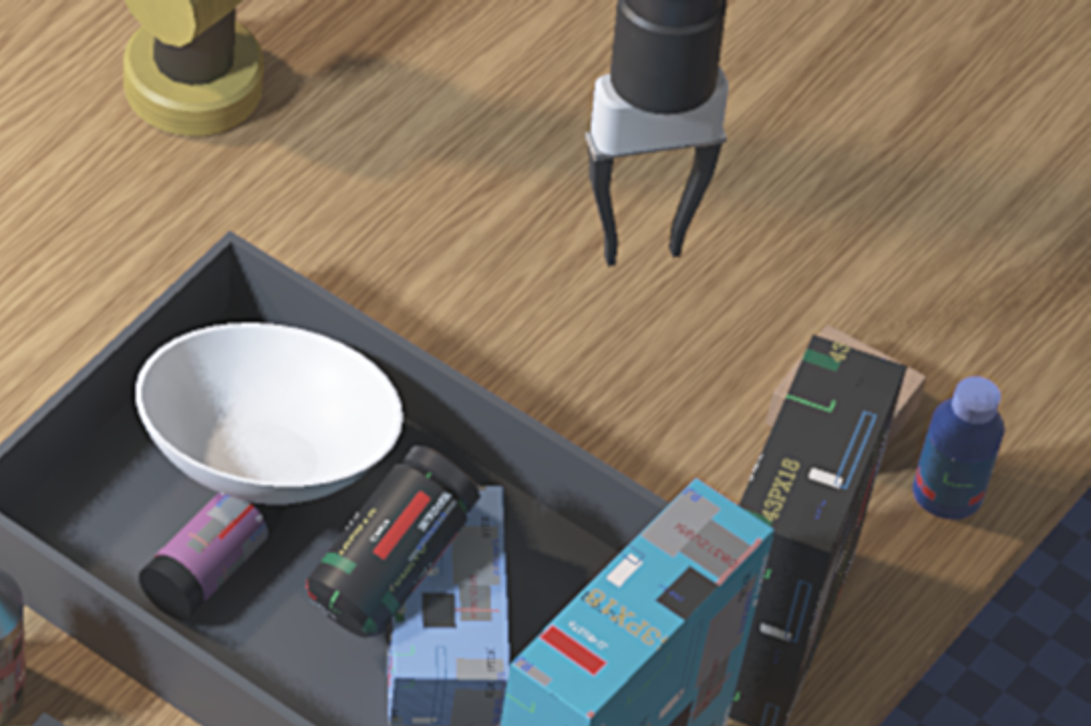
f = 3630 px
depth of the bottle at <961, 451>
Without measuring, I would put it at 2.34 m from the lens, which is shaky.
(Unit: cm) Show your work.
True size: about 4.9 cm
Opposite edges: (926, 436), (995, 458)
Apparent size = sqrt((995 - 926)^2 + (458 - 436)^2) = 72 px
Depth = focal length * true size / apparent size = 3630 * 4.9 / 72 = 247.0 cm
